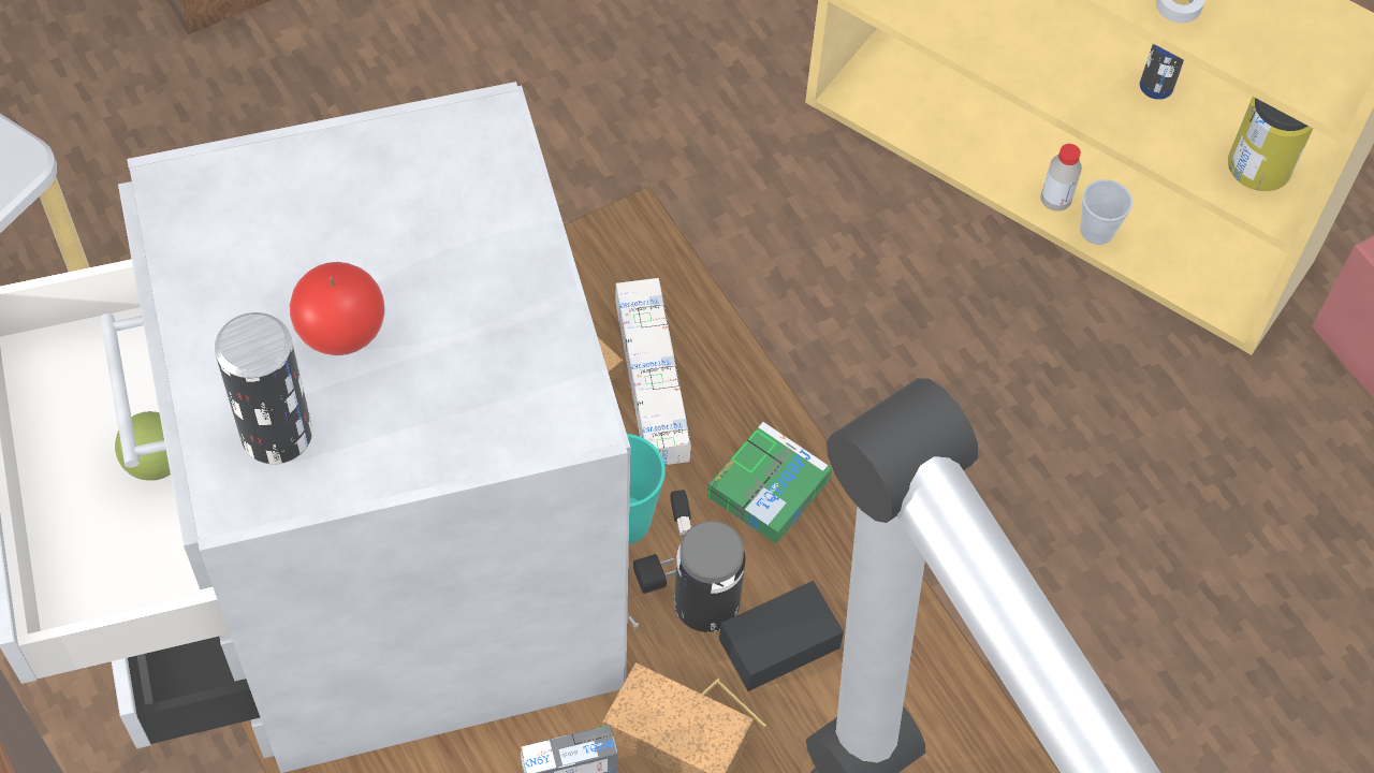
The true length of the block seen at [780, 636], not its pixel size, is 0.11 m.
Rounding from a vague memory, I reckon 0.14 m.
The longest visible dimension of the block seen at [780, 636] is 0.11 m.
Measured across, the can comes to 0.05 m.
